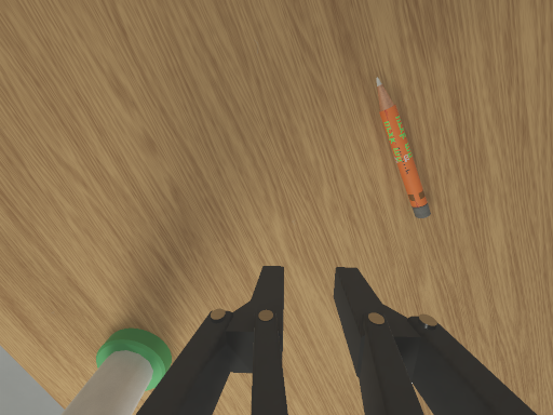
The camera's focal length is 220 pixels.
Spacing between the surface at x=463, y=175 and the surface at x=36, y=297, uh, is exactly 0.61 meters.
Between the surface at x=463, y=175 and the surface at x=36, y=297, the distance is 0.61 meters.
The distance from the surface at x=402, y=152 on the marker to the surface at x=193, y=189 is 0.24 meters.
